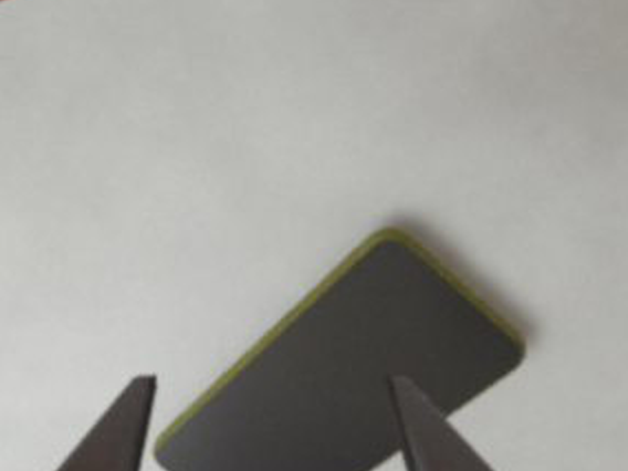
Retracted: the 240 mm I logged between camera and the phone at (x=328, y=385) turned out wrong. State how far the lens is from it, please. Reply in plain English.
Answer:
Looks like 215 mm.
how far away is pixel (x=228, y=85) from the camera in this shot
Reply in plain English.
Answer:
I'd say 184 mm.
